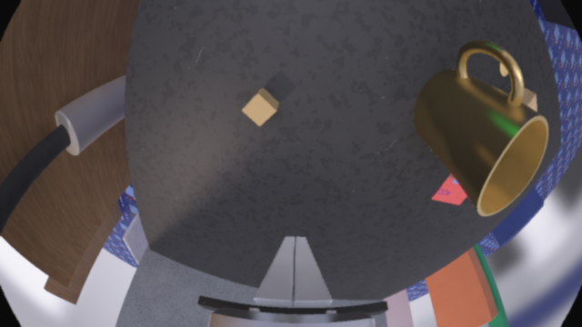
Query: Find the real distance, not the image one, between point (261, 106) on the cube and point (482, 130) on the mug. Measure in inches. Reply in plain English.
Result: About 6.4 inches, straight-line.
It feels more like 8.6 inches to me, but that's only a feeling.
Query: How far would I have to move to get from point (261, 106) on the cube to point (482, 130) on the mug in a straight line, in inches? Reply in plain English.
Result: Roughly 6.4 inches.
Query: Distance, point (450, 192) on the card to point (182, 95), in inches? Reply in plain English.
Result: Around 14.7 inches, point to point.
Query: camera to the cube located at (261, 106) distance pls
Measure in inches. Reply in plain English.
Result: It's 6 inches away.
